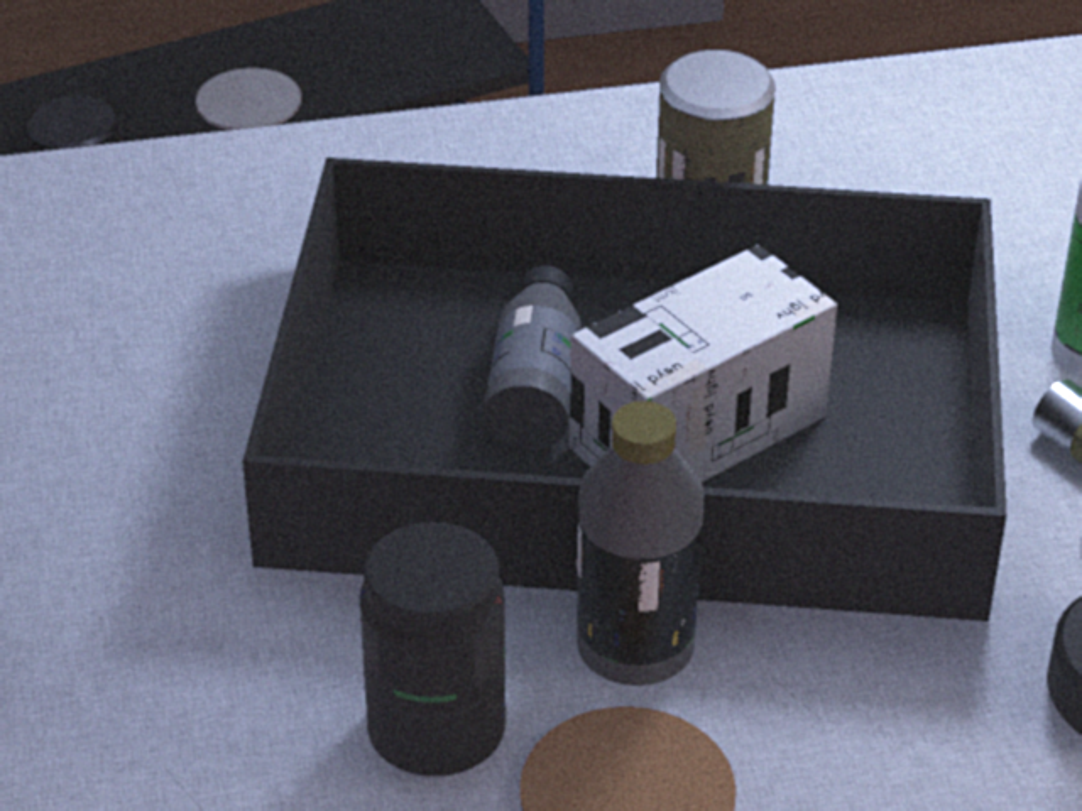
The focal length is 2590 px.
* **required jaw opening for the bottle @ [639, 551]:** 59 millimetres.
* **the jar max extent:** 124 millimetres.
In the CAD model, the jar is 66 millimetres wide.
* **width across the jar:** 66 millimetres.
